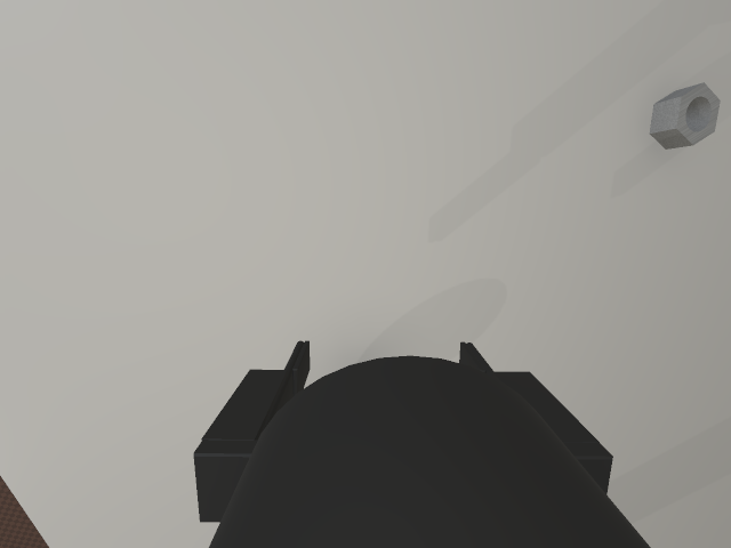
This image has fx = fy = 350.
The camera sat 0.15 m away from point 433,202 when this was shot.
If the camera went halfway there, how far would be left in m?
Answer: 0.075 m
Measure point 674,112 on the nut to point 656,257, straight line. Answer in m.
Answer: 0.07 m
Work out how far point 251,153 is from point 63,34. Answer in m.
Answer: 0.064 m
